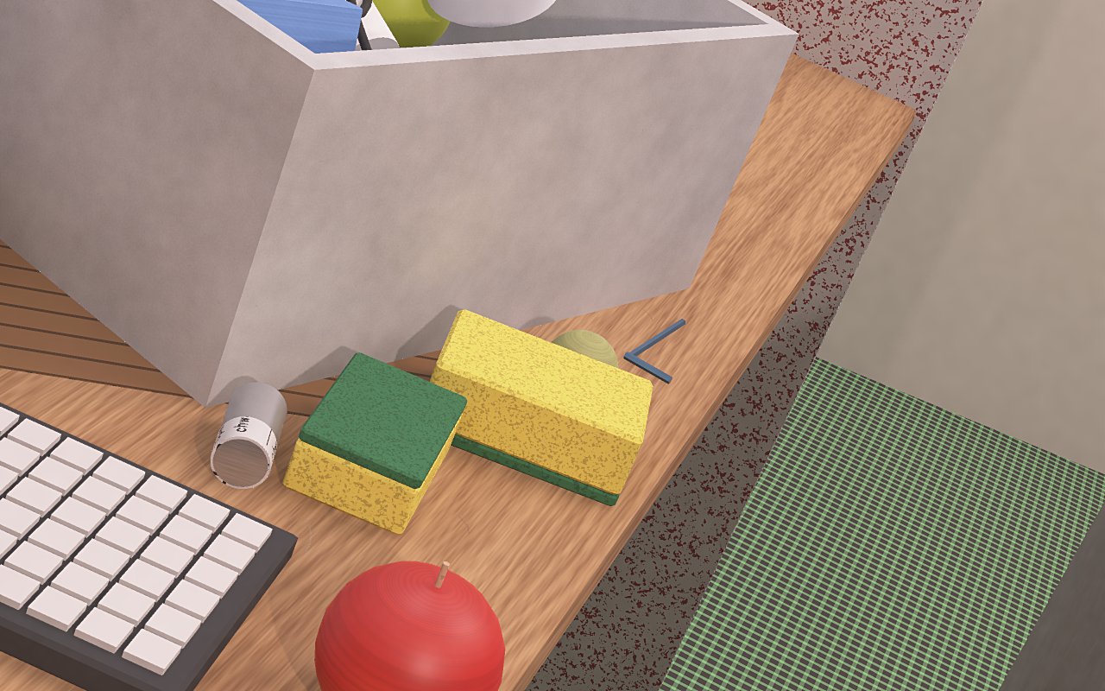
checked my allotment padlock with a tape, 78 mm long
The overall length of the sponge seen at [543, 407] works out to 103 mm.
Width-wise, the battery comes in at 26 mm.
